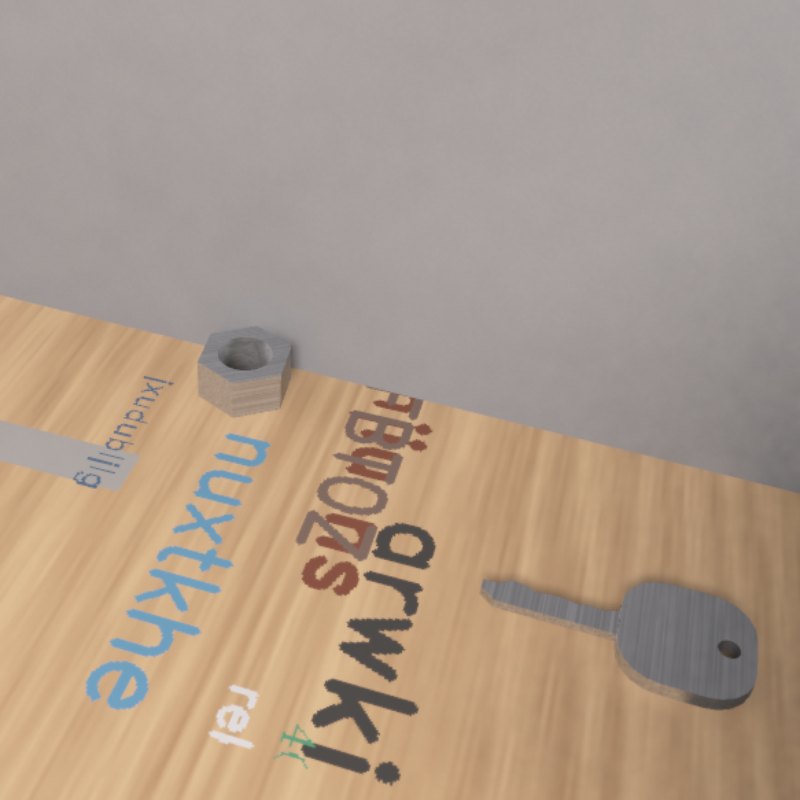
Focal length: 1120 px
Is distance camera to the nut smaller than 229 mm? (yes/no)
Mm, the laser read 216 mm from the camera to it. yes
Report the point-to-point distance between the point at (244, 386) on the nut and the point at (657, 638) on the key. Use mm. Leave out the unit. 86
